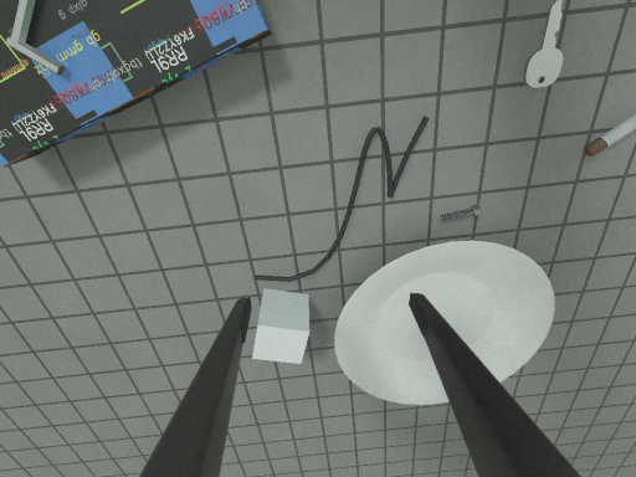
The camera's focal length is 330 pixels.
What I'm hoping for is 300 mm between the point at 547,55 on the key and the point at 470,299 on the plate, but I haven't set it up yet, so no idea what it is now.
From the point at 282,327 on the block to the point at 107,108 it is 175 mm.
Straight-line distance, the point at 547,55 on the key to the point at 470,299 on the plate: 188 mm.
